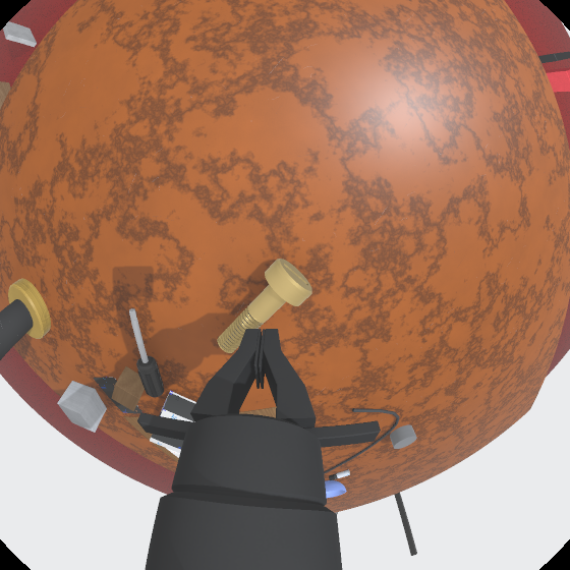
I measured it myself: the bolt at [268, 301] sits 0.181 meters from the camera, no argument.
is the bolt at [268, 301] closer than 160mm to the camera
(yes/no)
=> No.
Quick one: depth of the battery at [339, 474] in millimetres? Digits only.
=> 416
